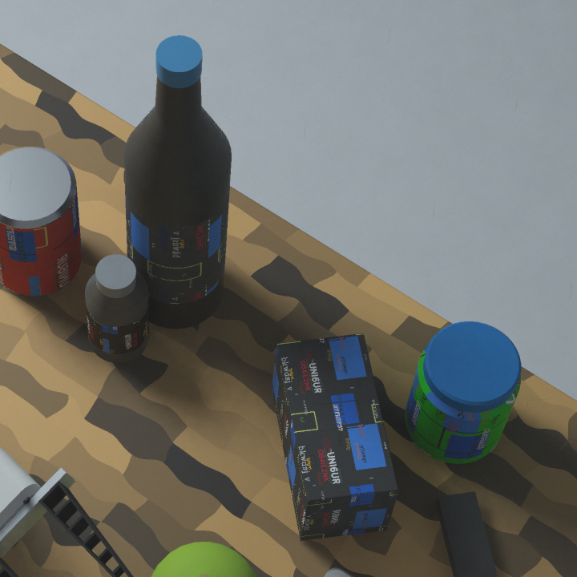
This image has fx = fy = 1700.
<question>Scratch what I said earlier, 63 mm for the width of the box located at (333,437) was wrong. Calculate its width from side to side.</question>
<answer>78 mm</answer>
